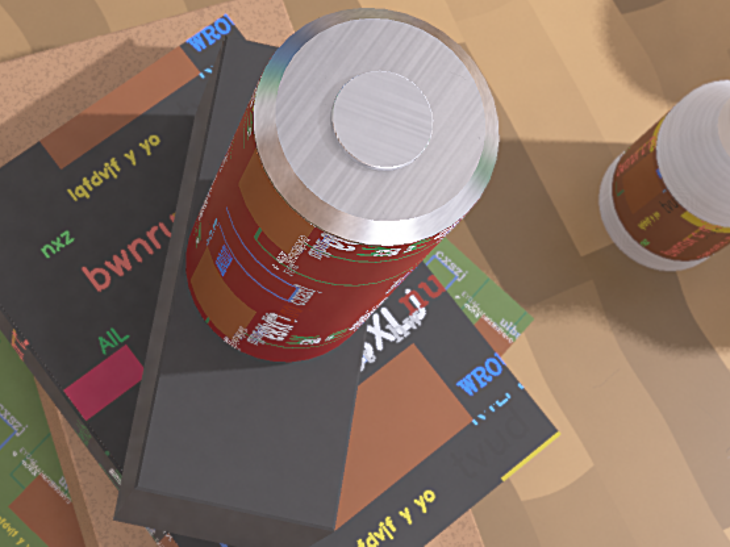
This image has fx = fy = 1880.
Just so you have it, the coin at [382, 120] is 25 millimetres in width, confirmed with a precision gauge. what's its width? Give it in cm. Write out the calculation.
Actual size = 2.5 cm, as given
No estimate is needed, so the answer is 2.5 cm.
